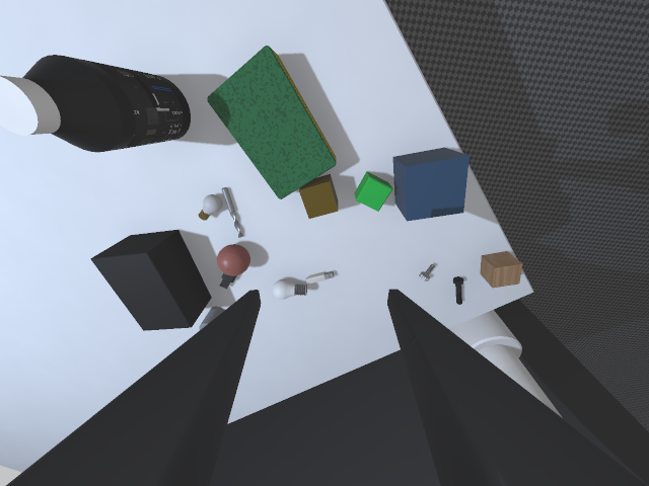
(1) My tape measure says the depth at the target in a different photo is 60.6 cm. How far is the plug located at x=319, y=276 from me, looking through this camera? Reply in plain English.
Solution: The camera is separated from the plug located at x=319, y=276 by 34 cm.
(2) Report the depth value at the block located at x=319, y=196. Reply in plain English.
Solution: The z-distance from the camera to the block located at x=319, y=196 is 25.6 cm.
